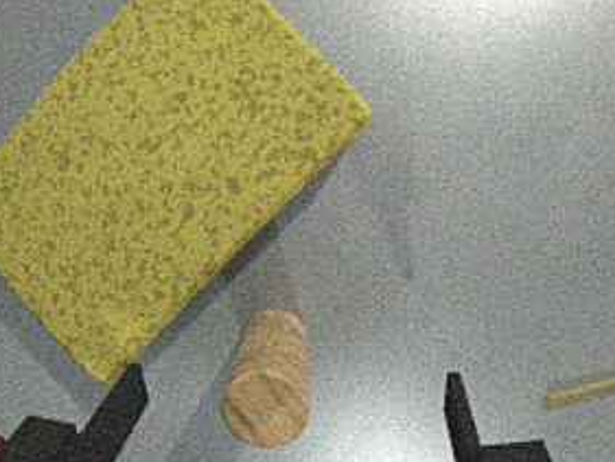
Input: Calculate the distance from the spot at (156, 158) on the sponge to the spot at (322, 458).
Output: It comes to 114 mm.
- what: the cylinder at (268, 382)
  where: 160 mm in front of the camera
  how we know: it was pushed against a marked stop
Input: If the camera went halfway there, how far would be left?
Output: That comes to 80 mm.
